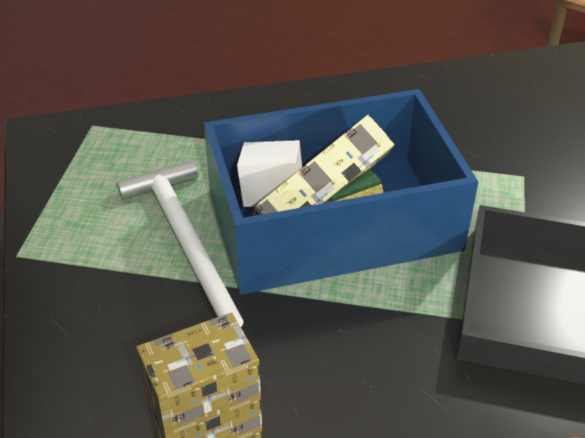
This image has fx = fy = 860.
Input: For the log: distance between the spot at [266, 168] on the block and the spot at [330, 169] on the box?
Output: About 3.3 inches
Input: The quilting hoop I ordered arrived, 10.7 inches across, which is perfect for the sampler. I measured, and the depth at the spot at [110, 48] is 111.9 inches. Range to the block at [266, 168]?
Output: About 43 inches
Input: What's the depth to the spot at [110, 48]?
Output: 111.9 inches
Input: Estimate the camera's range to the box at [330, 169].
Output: About 42 inches
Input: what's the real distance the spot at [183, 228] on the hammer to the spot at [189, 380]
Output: About 15.3 inches
